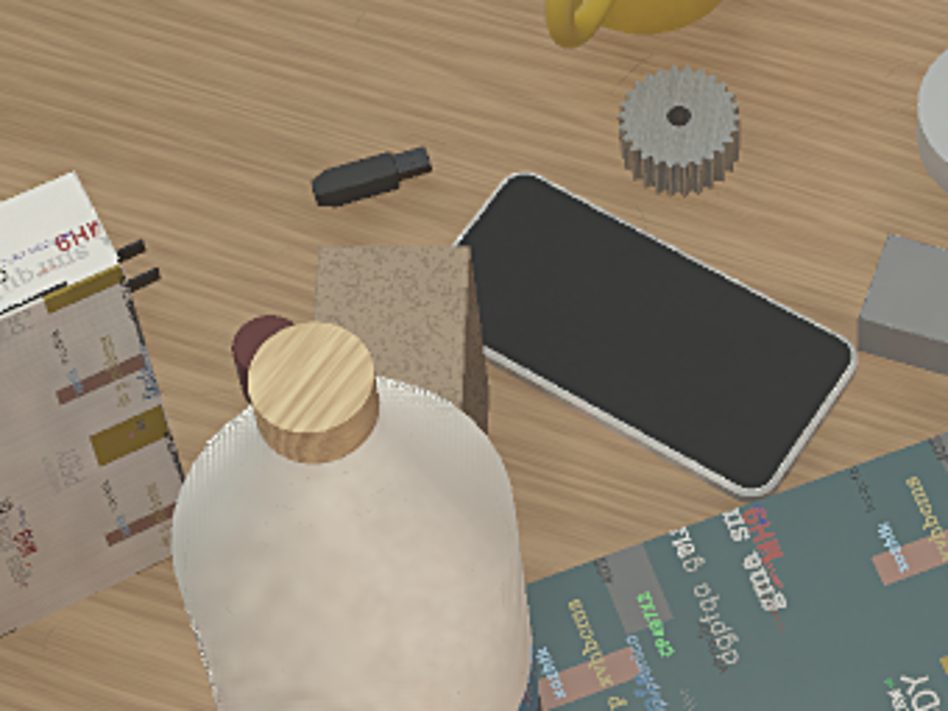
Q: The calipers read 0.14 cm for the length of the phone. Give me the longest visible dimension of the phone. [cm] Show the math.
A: 0.14 cm can't be right, so I'll go by the picture.
Depth ≈ 120.8 cm
Endpoints: (460, 237), (816, 433)
Apparent span = √((816 - 460)² + (433 - 237)²) = 406 px
Focal length ≈ 3580 px
Real span = depth × apparent span / focal length = 120.8 × 406 / 3580 = 13.7 cm
